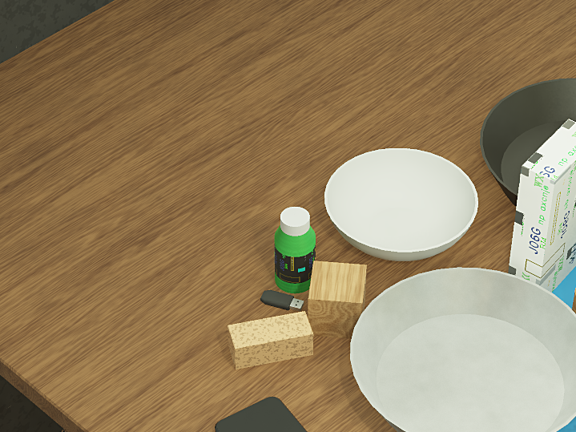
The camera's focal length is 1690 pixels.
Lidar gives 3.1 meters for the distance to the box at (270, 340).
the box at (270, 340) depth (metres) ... 3.1
